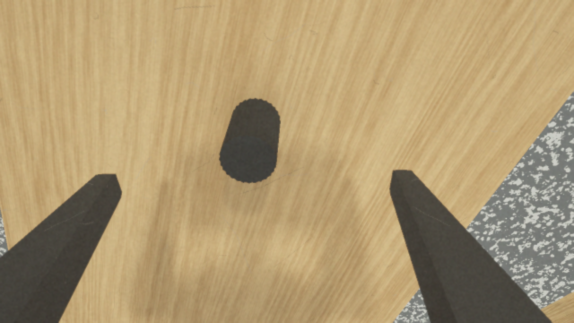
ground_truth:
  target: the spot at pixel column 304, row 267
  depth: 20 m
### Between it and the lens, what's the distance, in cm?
I think there's been a mix-up: it looks like 20.1cm, not 20 m.

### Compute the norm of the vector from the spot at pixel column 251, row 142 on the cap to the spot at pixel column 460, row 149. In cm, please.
8.9cm

